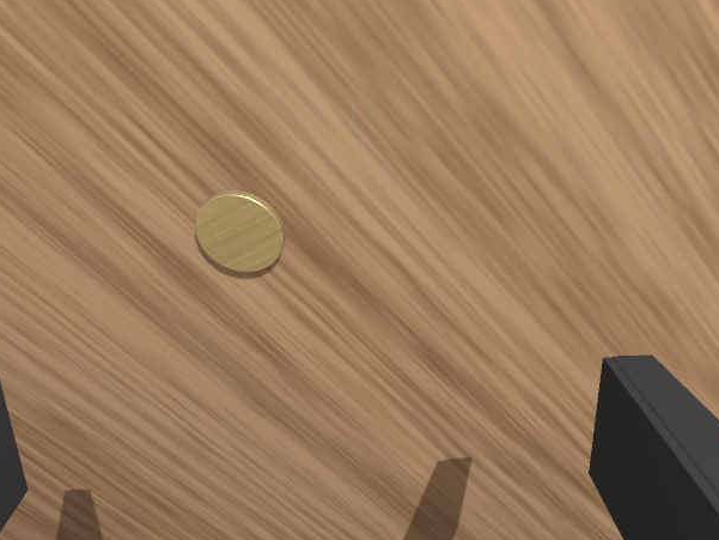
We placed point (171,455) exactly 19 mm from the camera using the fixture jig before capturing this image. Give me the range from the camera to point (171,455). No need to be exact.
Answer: 19 mm can't be right. It looks like about 19 cm.
